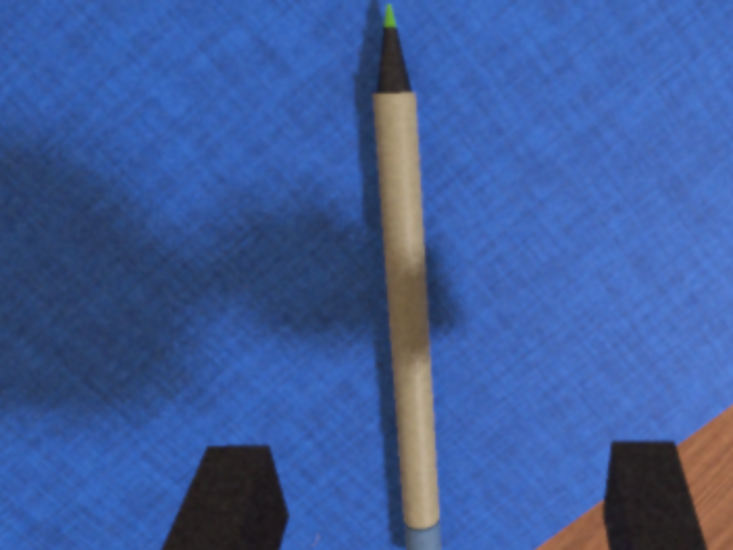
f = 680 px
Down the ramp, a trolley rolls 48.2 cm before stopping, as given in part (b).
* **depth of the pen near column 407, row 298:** 15.9 cm
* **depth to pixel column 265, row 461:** 12.4 cm
